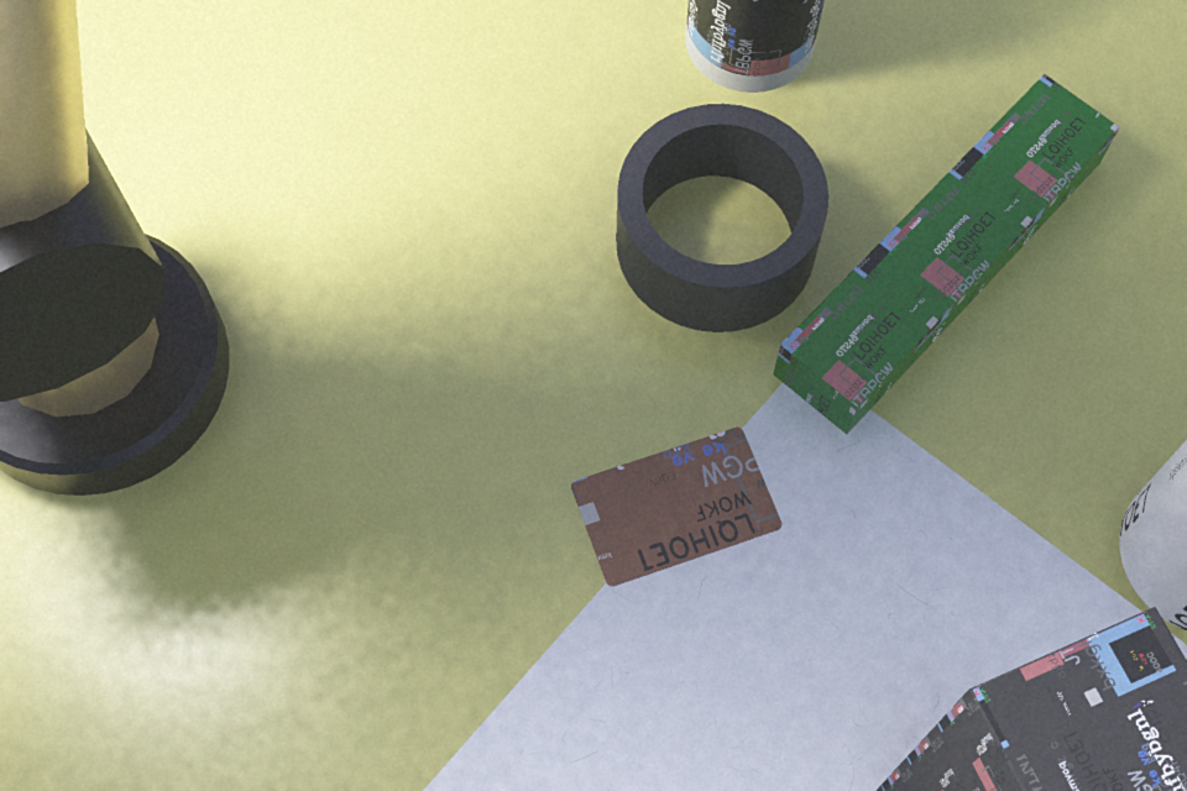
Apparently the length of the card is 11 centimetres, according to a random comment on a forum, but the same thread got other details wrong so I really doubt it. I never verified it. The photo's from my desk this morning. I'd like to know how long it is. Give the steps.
Distance ≈ 75.9 cm
Edge pixels: (588, 535), (761, 476)
Size in pixels = √((761 - 588)² + (535 - 476)²) = 183 px
Focal length ≈ 1640 px
Physical size = distance · size in pixels / focal length = 75.9 · 183 / 1640 = 8.5 cm
